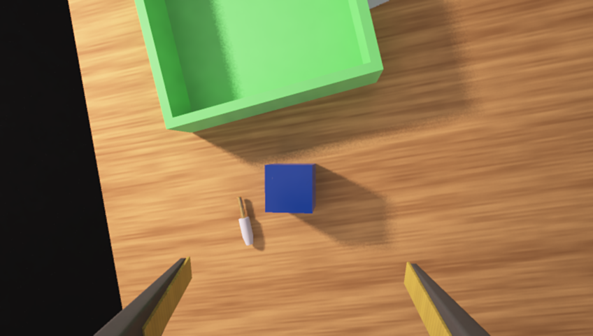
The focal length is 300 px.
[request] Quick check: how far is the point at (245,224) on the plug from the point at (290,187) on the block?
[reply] about 5.8 centimeters
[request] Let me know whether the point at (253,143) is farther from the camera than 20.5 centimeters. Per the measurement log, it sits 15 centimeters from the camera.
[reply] no
